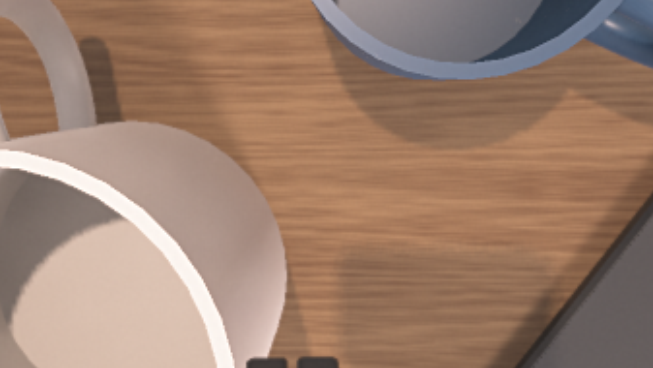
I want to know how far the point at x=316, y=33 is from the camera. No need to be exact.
25 cm or so.
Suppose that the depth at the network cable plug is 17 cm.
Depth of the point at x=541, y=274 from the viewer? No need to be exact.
26 cm.
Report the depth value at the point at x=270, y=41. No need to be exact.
Estimated at 25 cm.
